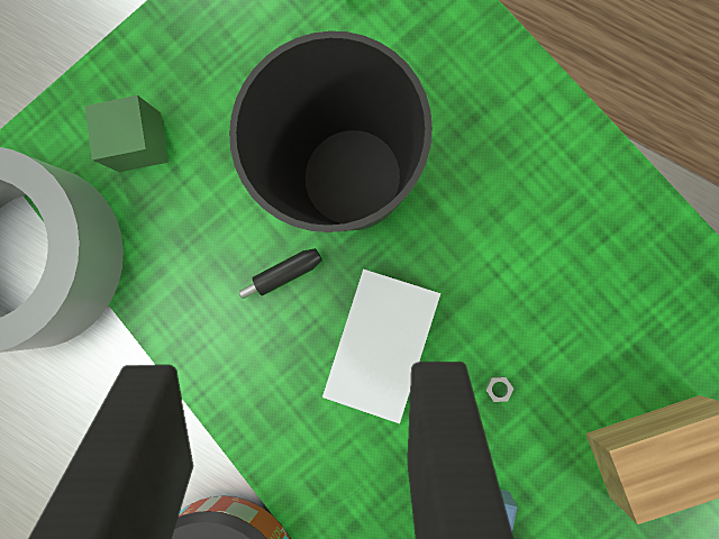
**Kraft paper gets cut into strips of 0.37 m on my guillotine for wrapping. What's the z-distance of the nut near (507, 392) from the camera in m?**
0.333 m

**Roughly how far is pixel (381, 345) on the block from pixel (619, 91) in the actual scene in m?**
0.839 m

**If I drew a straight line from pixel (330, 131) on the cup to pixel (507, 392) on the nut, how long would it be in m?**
0.174 m

